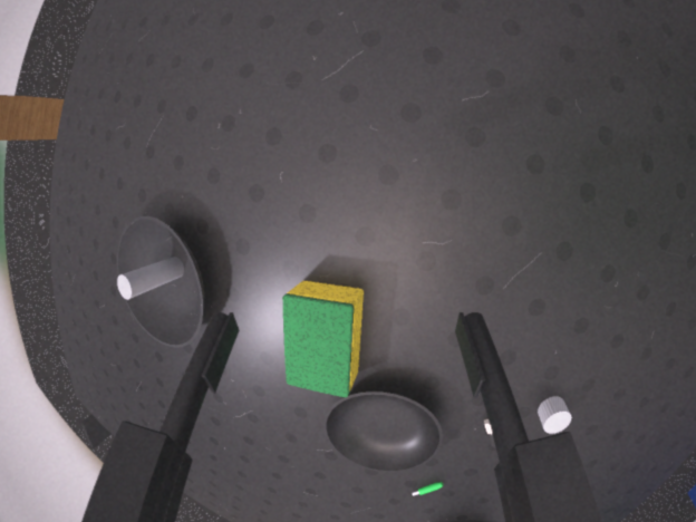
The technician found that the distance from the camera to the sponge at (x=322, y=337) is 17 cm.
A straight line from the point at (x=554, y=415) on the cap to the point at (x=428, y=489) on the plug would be 13 cm long.
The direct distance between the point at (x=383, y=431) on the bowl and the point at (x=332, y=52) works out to 26 cm.
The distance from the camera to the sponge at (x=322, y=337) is 17 cm.
